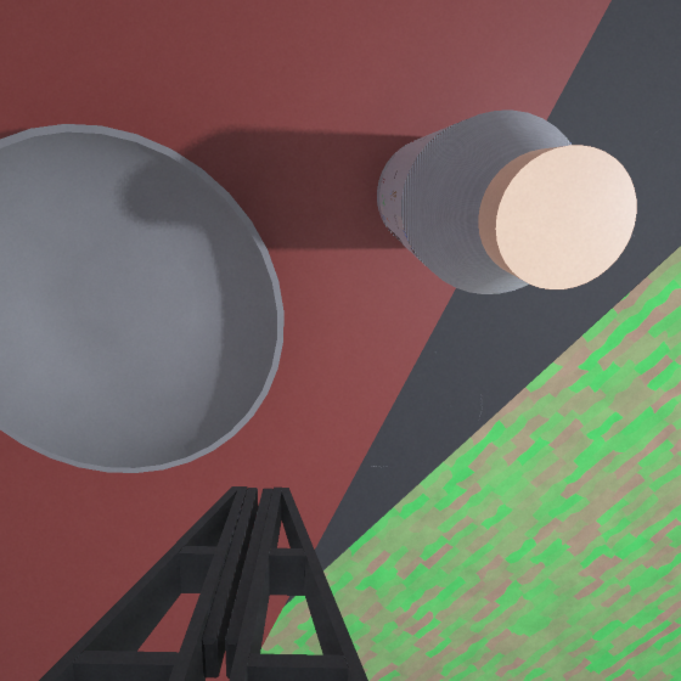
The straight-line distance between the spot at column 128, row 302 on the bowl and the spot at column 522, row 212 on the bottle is 21.4 cm.
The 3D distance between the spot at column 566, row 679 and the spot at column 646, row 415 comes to 76.3 cm.
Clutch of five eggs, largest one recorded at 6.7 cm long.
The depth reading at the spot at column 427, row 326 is 26.8 cm.
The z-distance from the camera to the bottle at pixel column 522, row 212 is 10.3 cm.
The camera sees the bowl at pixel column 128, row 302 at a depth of 25.6 cm.
